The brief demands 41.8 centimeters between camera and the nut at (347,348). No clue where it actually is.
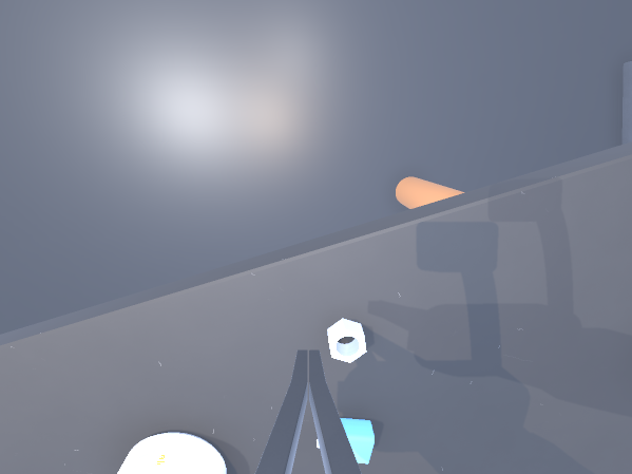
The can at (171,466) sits 21.8 centimeters from the camera.
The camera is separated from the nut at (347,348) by 22 centimeters.
